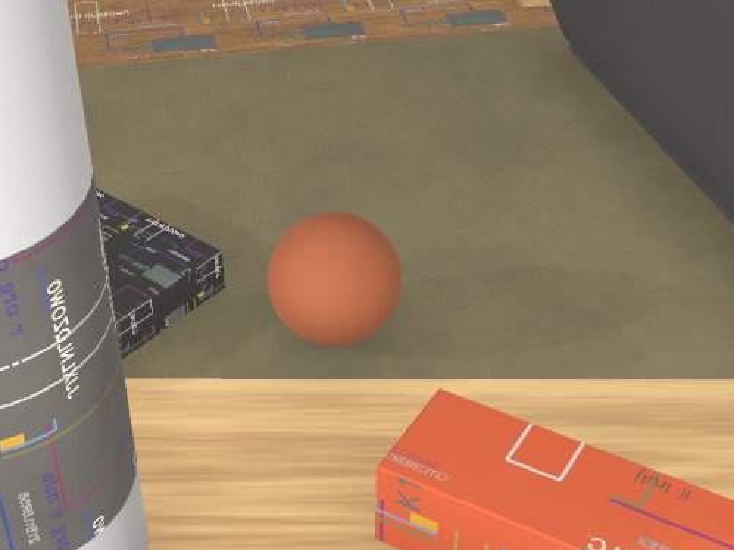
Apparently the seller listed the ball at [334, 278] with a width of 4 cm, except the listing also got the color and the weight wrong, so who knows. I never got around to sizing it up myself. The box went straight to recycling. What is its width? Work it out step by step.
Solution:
Distance ≈ 52.5 cm
Endpoints: (268, 279), (400, 279)
Size in the image = 400 - 268 = 132 px
Focal length ≈ 1290 px
Physical size = distance * size in the image / focal length = 52.5 * 132 / 1290 = 5.4 cm
